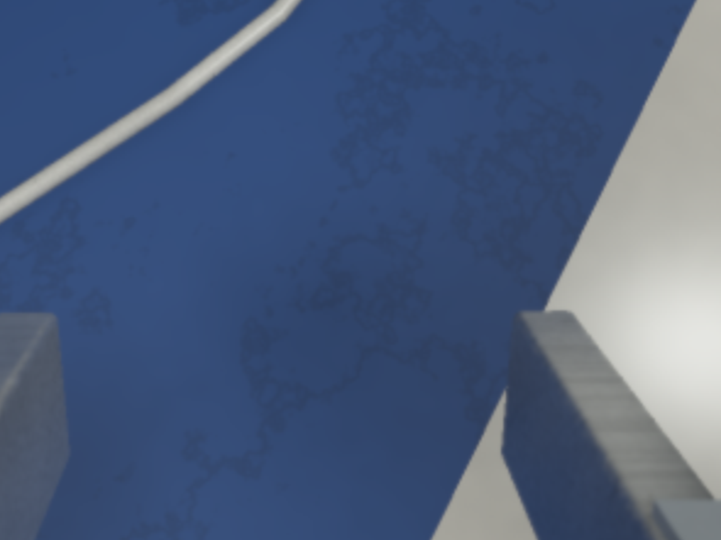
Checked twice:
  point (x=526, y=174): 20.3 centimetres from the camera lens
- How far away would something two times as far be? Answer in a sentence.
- That comes to 40.6 centimetres.
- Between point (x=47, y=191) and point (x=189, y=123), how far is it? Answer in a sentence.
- The 3D distance between point (x=189, y=123) and point (x=47, y=191) comes to 3.7 centimetres.
